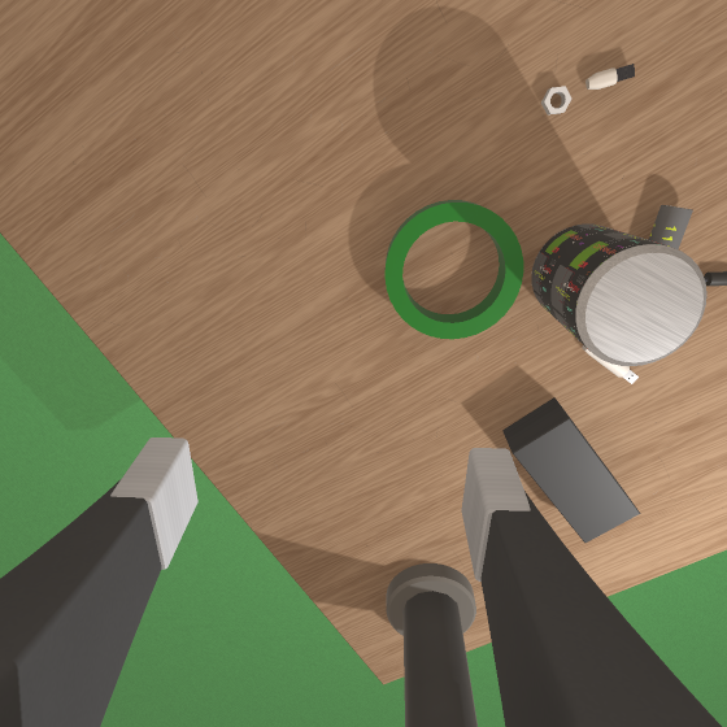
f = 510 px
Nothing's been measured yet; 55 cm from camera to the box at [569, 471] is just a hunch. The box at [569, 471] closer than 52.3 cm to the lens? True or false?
true
